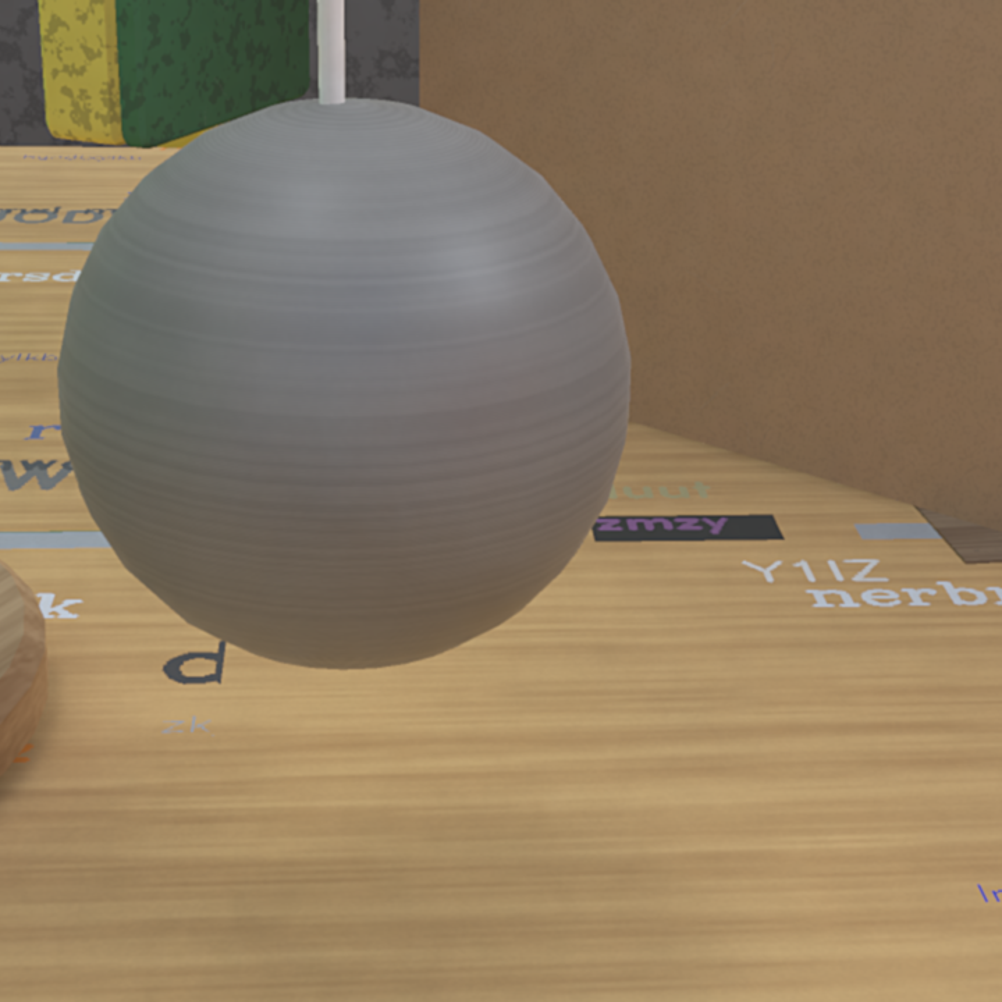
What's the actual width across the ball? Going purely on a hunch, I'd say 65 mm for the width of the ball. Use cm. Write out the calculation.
Depth ≈ 23.6 cm
Endpoints: (59, 384), (629, 384)
Apparent span = 629 - 59 = 570 px
Focal length ≈ 2110 px
Real span = depth * apparent span / focal length = 23.6 * 570 / 2110 = 6.4 cm
